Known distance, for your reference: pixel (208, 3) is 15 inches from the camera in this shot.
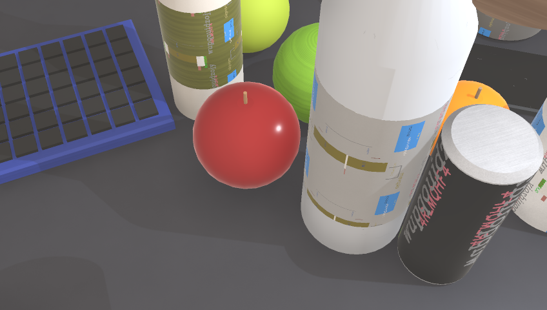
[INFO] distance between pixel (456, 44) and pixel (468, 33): 0.4 inches.
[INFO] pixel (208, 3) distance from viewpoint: 15 inches.
